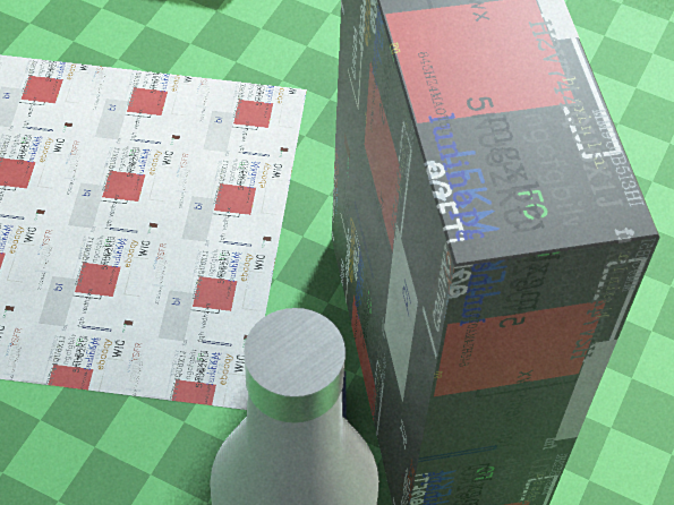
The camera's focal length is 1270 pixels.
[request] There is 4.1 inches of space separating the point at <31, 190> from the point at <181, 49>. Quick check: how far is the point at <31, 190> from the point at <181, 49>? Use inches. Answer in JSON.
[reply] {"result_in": 4.1}
